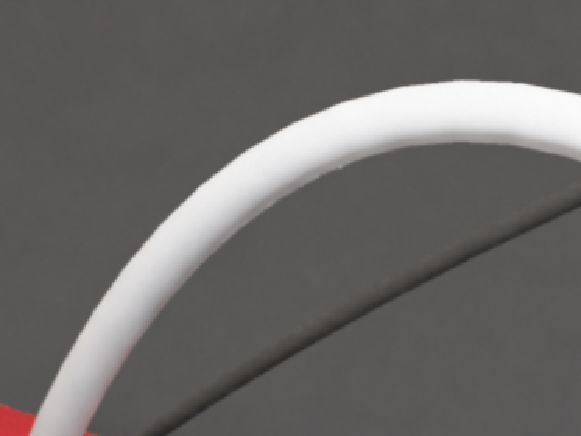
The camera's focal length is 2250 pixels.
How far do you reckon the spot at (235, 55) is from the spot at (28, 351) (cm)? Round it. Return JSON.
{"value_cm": 16}
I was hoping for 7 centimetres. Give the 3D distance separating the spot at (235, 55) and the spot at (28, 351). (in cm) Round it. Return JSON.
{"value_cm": 16}
